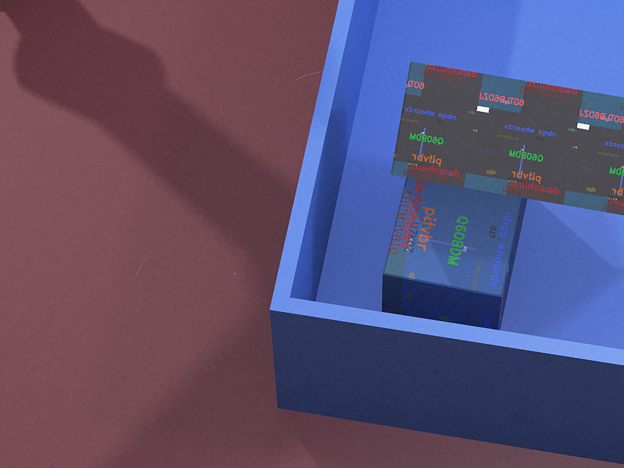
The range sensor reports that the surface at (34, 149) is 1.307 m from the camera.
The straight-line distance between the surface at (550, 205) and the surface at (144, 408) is 0.29 m.
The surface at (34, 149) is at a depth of 1.307 m.
